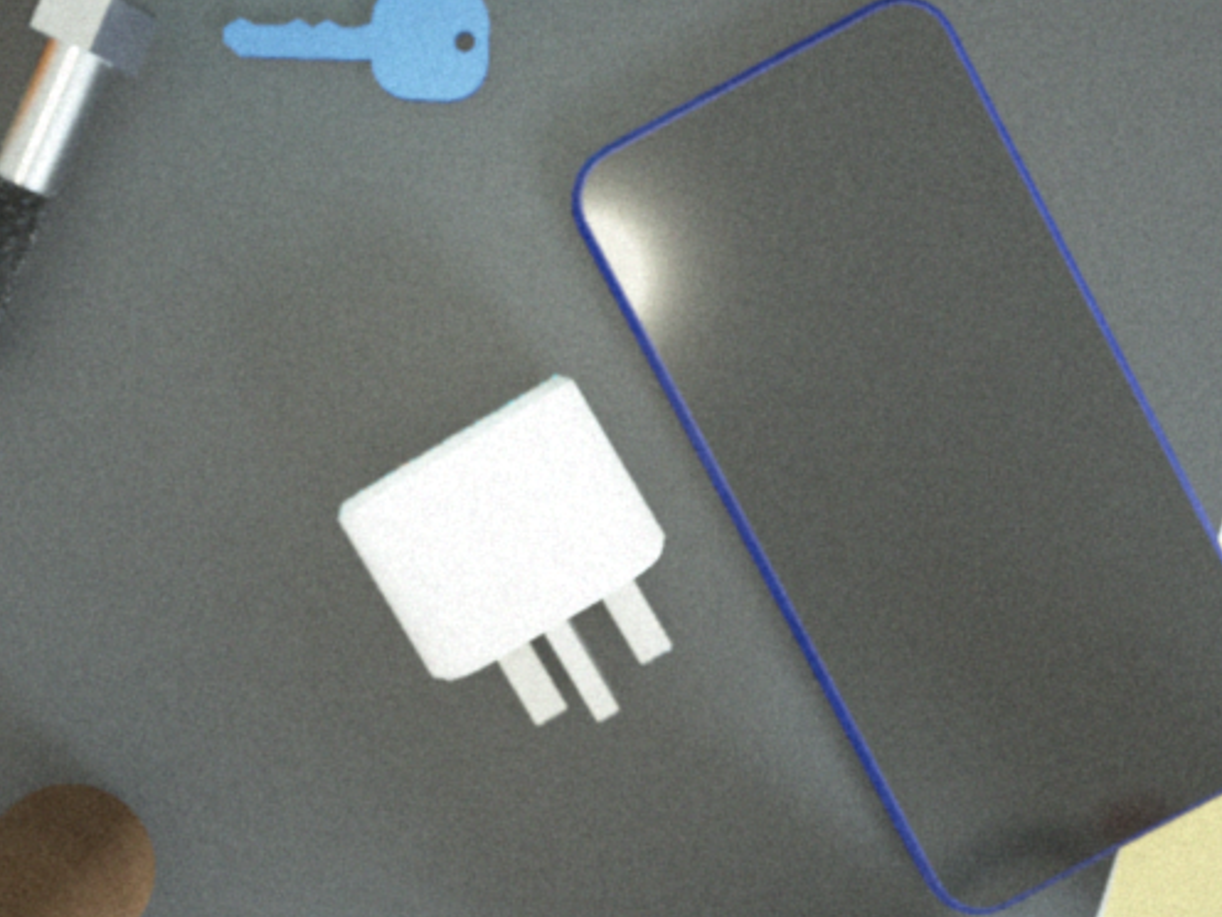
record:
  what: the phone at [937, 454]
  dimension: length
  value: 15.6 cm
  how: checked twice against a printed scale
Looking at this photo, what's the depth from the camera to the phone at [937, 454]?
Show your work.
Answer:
True size = 15.6 cm (as stated)
Edge pixels: (737, 75), (1136, 840)
Size in the image = sqrt((1136 - 737)^2 + (840 - 75)^2) = 863 px
Focal length ≈ 1280 px
Distance = focal length * true size / size in the image = 1280 * 15.6 / 863 = 23.1 cm
